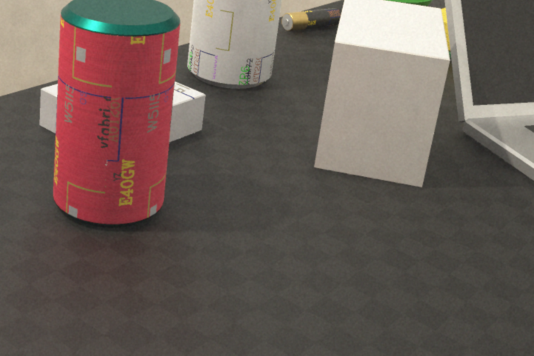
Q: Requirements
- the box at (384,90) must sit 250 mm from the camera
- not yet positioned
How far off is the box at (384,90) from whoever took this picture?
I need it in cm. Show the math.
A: Real span ≈ 7.2 cm
Edge pixels: (328, 79), (441, 99)
Span in the image = √((441 - 328)² + (99 - 79)²) = 115 px
Focal length ≈ 860 px
Distance = focal length × real span / span in the image = 860 × 7.2 / 115 = 53.8 cm
